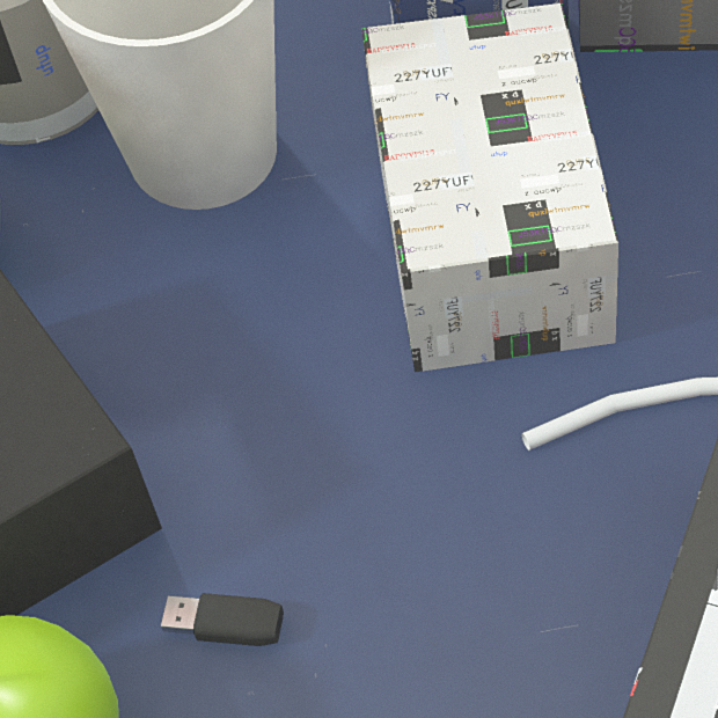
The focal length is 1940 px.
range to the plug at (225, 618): 675 millimeters
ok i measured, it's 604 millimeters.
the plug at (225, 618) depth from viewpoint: 604 millimeters
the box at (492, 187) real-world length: 119 millimeters
